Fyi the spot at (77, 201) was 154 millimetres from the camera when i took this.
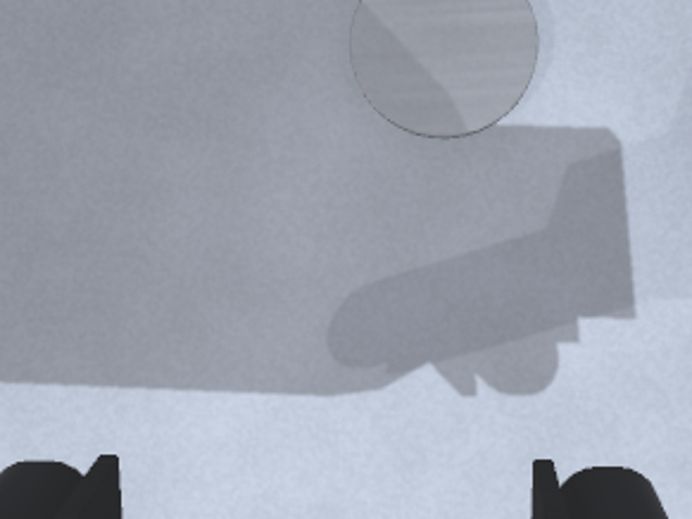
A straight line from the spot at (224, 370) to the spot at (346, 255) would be 25 millimetres long.
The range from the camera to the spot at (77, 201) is 154 millimetres.
